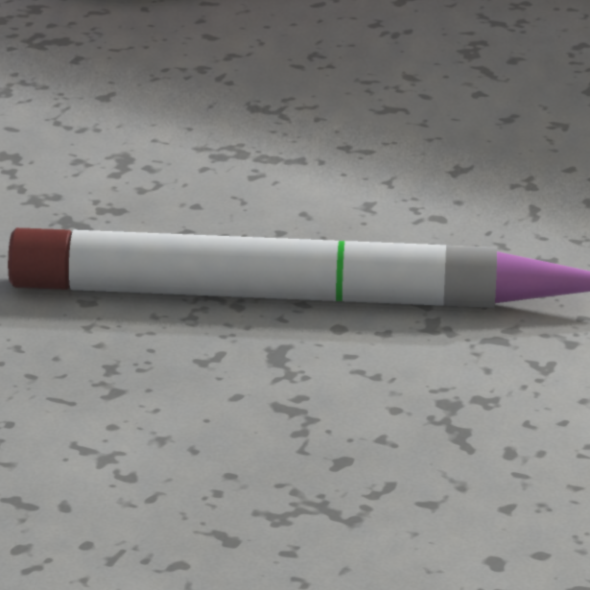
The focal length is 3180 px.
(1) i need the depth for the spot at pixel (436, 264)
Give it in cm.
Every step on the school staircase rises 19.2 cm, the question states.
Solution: Maybe 71.8 cm.
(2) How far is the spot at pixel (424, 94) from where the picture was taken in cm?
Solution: It's about 83.6 cm away.
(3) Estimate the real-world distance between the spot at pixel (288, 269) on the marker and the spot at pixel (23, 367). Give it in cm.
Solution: About 6.6 cm.
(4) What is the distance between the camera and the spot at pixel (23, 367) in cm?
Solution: 69.5 cm or so.
